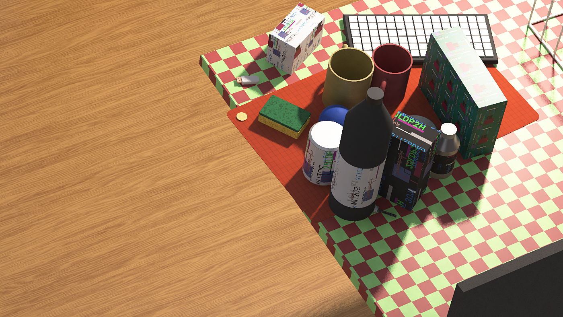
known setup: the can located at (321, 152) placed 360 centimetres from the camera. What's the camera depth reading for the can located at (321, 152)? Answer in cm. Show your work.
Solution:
Depth = 360.0 cm (given)
There's nothing to calculate: the depth is 360.0 cm.
